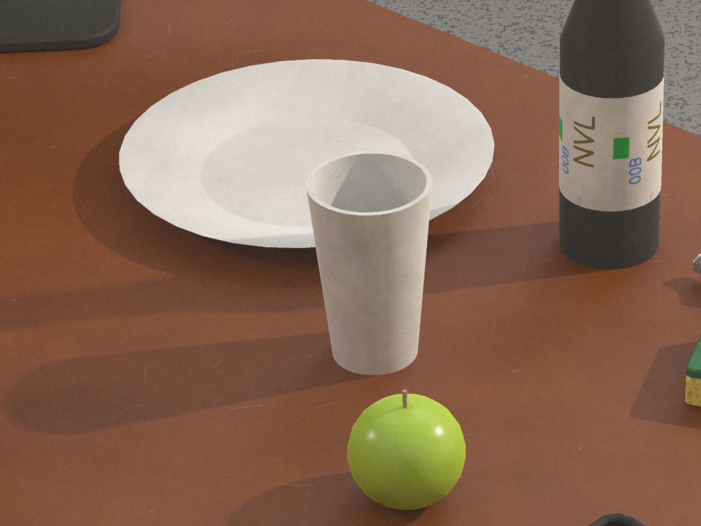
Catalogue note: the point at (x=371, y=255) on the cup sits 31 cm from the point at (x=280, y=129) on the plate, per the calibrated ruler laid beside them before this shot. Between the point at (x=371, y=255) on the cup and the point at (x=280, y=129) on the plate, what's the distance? 31 cm.
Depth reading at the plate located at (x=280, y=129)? Roughly 193 cm.
